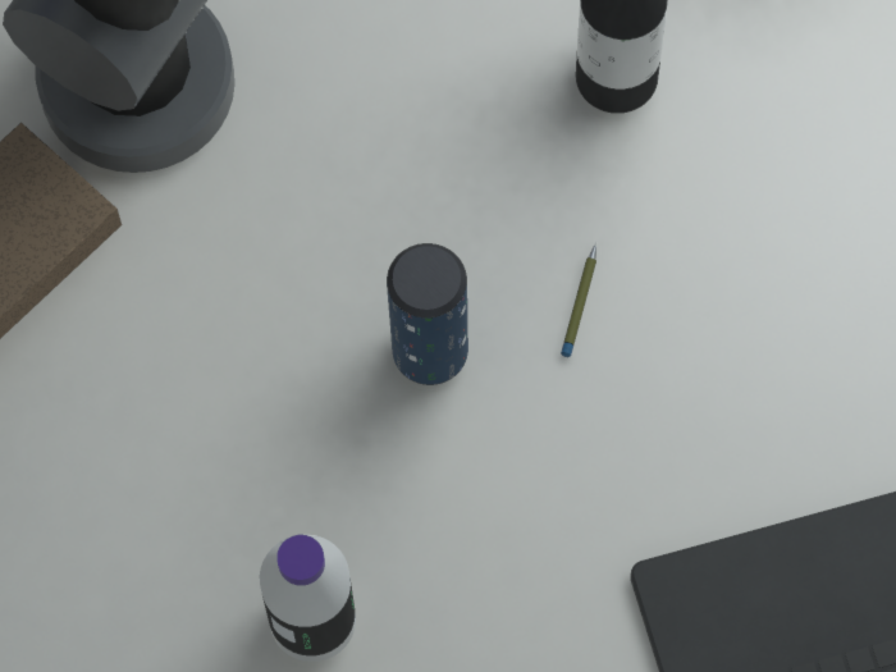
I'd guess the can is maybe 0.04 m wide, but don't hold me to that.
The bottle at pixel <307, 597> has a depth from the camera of 1.91 m.
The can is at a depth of 1.96 m.
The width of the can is 0.05 m.
